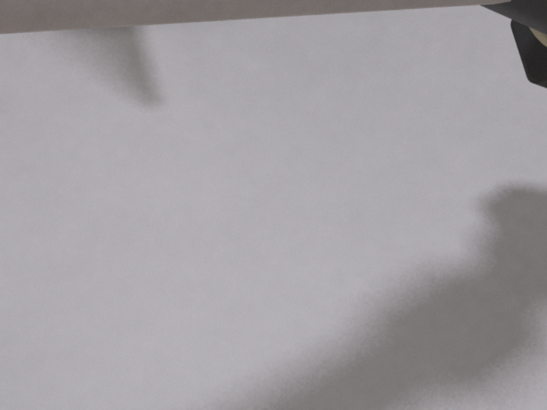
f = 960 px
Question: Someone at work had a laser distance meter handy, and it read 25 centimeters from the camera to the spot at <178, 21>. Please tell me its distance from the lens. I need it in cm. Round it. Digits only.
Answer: 25

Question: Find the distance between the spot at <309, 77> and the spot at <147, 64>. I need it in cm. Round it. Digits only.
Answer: 12

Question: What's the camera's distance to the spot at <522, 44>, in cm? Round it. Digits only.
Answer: 46

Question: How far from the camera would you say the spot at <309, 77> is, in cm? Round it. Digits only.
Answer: 67

